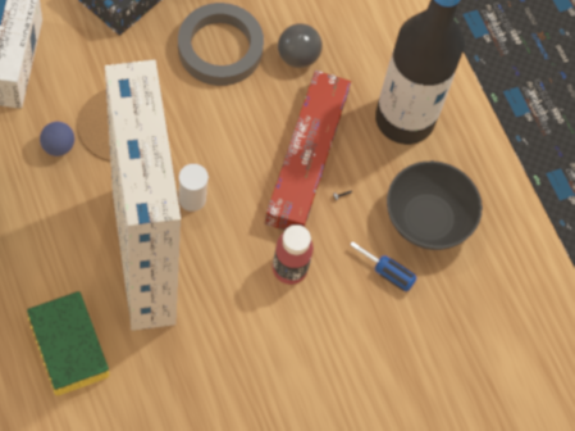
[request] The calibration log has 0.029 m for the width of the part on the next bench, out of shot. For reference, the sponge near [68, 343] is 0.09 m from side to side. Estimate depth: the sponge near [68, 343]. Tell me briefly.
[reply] Along the camera's viewing axis, the sponge near [68, 343] is 2.26 m out.
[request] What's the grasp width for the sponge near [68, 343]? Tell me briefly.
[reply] The sponge near [68, 343] measures 0.09 m across.
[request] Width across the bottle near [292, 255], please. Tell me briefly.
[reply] Measured across, the bottle near [292, 255] comes to 0.06 m.
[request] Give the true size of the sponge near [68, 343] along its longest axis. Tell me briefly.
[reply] The overall length of the sponge near [68, 343] works out to 0.14 m.
